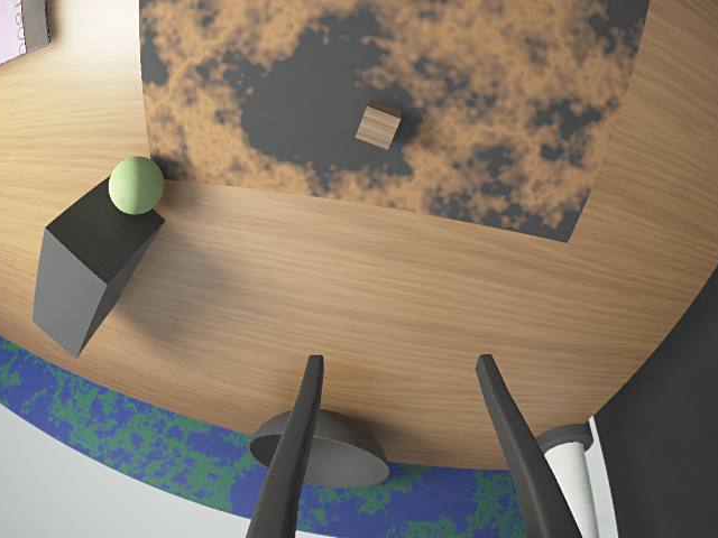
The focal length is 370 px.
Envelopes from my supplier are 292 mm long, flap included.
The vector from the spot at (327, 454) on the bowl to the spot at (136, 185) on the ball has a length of 419 mm.
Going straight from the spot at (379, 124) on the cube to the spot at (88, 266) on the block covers 209 mm.
